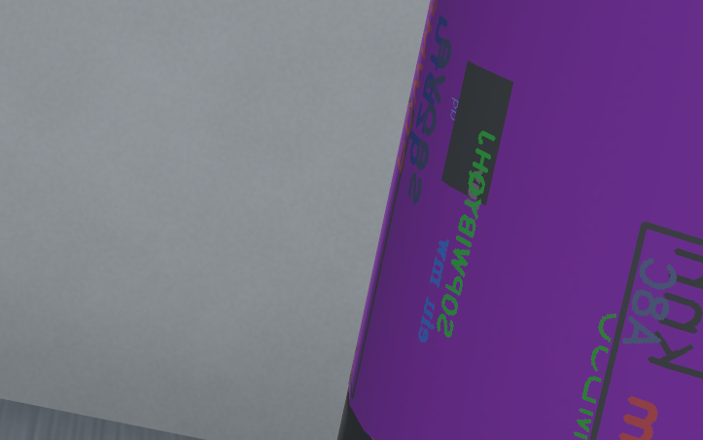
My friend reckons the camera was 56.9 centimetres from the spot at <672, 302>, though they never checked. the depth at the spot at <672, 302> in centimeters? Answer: 22
